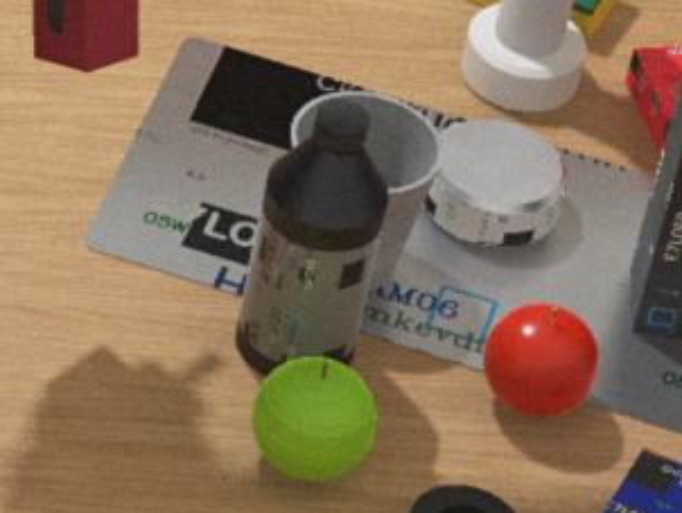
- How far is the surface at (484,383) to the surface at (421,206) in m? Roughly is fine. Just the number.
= 0.1
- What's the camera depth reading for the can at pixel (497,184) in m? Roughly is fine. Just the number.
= 2.7
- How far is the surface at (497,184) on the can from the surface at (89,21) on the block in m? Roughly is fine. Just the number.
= 0.3
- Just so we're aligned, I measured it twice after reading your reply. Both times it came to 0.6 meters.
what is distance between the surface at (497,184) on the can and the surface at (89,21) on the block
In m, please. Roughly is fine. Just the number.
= 0.6
